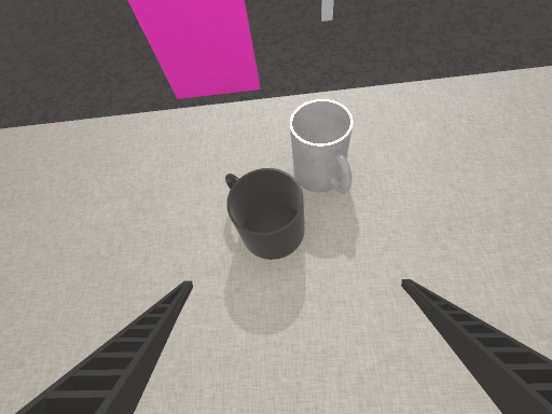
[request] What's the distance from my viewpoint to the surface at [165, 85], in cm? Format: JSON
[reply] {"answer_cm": 194}
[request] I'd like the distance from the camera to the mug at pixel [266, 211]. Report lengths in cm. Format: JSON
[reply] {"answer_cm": 43}
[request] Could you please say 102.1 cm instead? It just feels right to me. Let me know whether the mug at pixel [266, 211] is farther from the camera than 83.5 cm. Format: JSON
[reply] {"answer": false}
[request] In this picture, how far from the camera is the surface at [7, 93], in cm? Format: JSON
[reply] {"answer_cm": 208.3}
